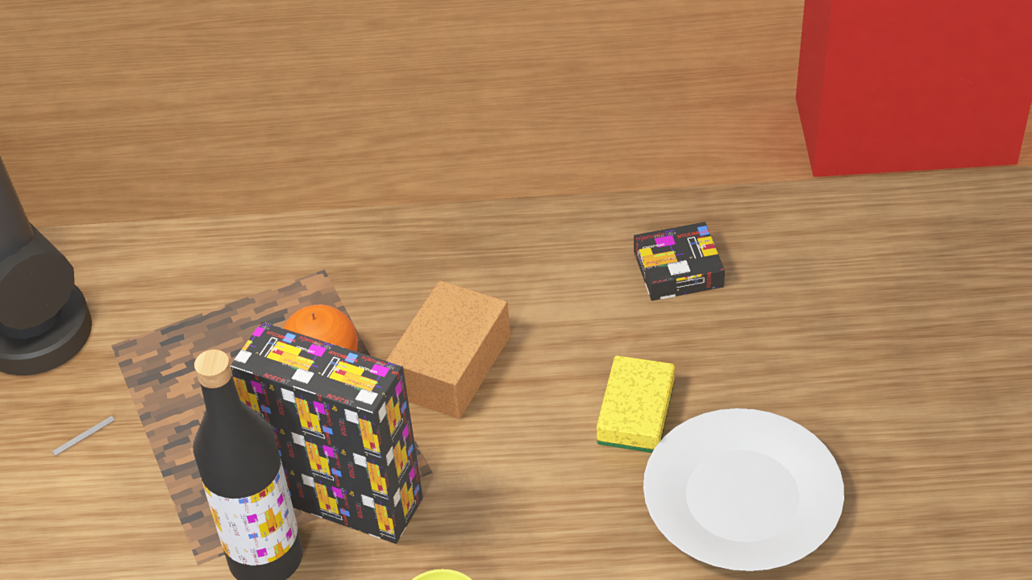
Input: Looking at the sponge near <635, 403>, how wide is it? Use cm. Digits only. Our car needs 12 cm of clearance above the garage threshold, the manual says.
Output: 7
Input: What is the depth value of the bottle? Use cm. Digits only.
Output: 158
